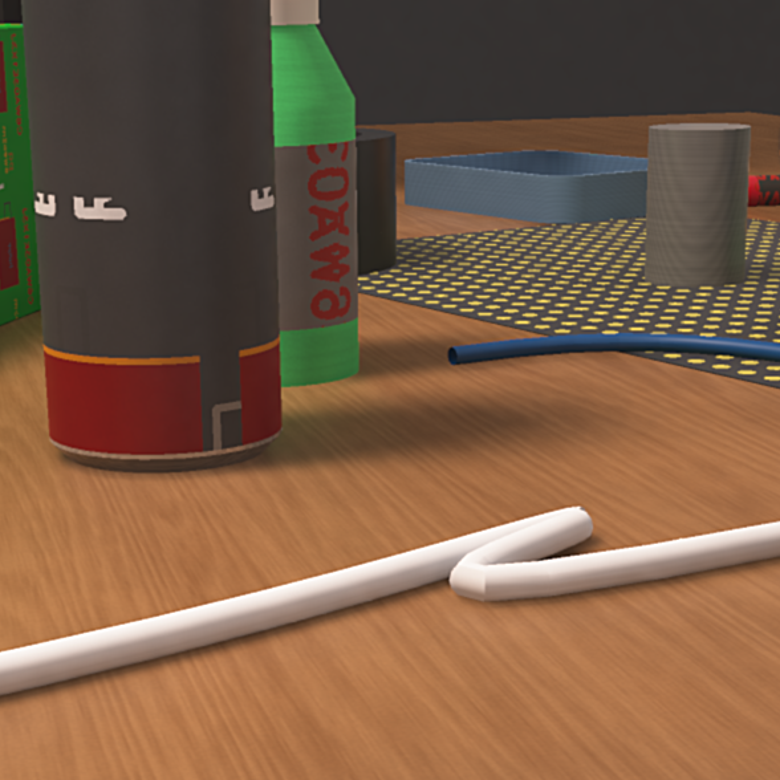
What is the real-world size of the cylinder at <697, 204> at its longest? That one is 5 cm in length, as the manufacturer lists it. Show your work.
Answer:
Physical size = 5.0 cm (as stated)
There's nothing to calculate: the length is 5.0 cm.
